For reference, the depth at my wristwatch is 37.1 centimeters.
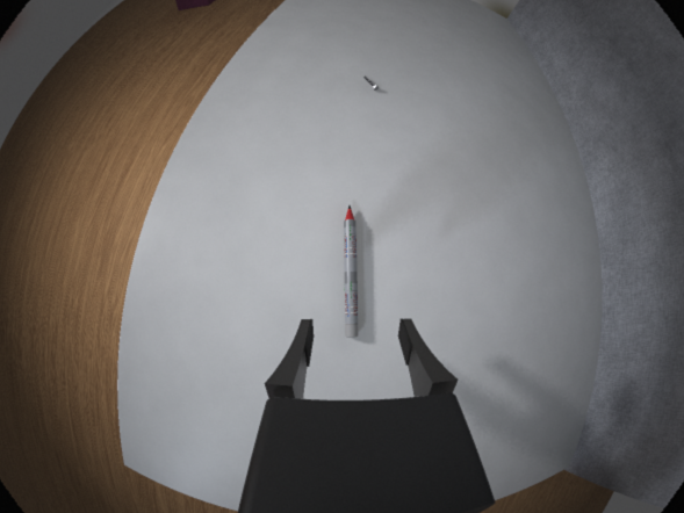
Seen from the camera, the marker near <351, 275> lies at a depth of 25.2 centimeters.
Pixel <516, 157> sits 34.6 centimeters from the camera.
